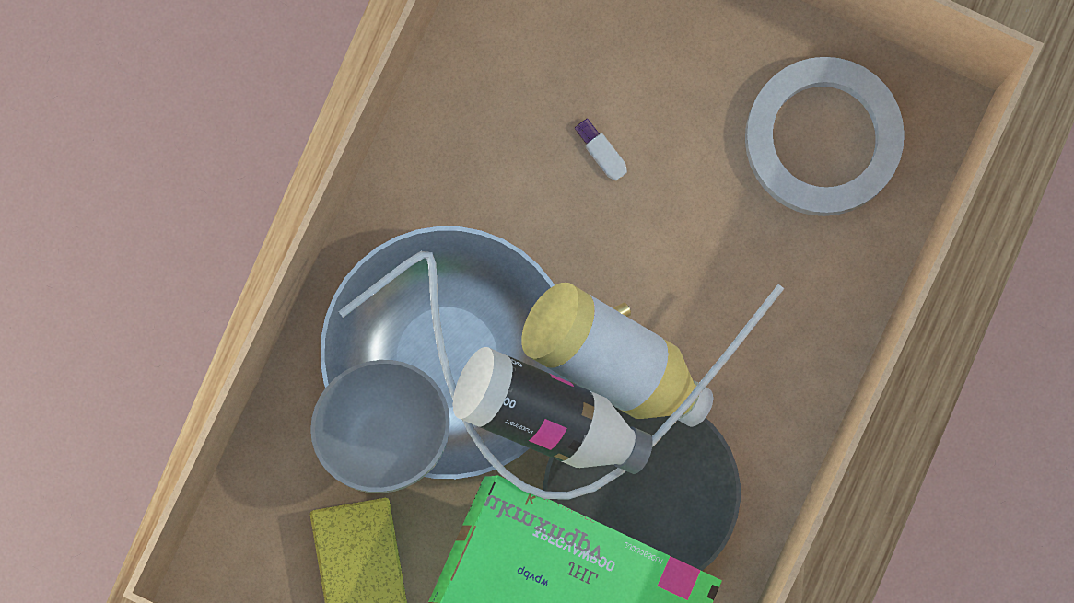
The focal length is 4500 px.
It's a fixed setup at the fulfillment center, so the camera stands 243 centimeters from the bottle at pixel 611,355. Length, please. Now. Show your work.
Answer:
Depth = 243.0 cm (from the question)
Edges: (532, 309), (684, 399)
Size in pixels = √((684 - 532)² + (399 - 309)²) = 177 px
Actual size = depth · size in pixels / focal length = 243.0 · 177 / 4500 = 9.6 cm
